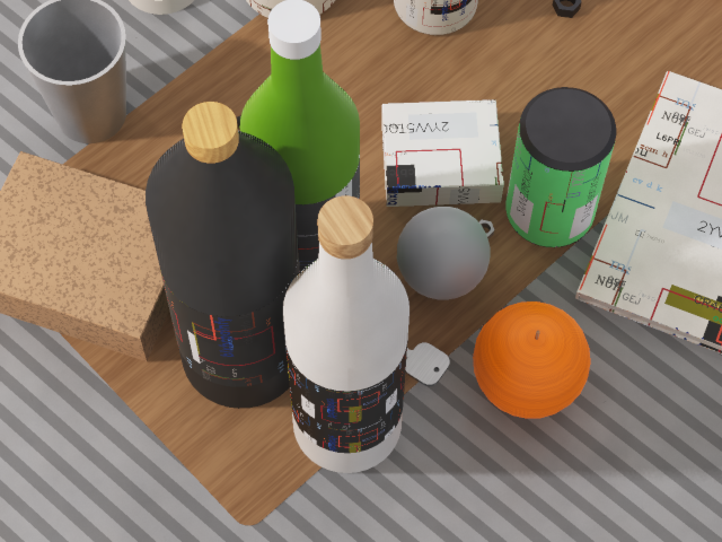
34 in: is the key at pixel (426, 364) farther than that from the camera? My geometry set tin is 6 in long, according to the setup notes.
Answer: yep
